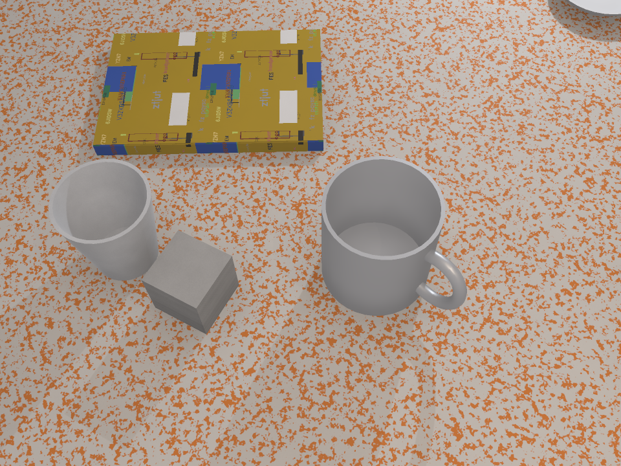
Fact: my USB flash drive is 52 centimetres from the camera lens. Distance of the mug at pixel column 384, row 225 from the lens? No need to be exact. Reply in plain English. About 58 centimetres.
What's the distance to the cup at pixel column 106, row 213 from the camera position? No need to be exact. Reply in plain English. Estimated at 56 centimetres.
